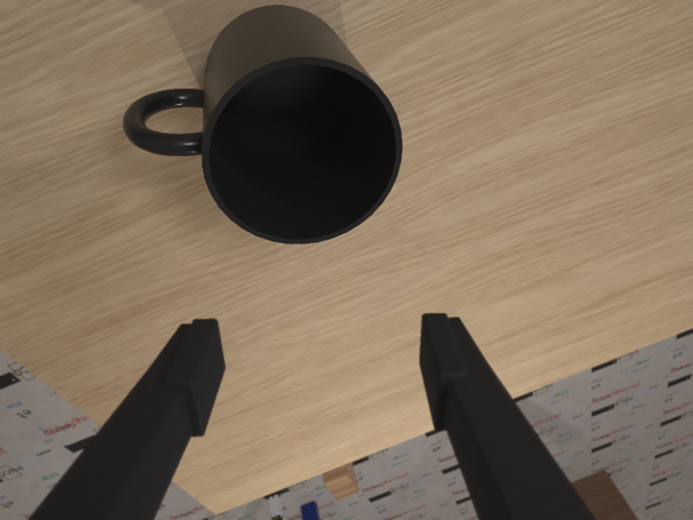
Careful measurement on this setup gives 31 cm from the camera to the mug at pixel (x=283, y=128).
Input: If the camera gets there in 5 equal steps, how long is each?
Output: Going by the figure you gave, it's 6.2 cm.
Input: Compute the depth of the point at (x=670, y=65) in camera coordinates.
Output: The depth is 34.7 cm.
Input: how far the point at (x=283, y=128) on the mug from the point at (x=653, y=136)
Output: Straight line: 28.9 cm.
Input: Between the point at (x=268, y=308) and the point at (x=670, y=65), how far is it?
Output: Straight line: 35 cm.
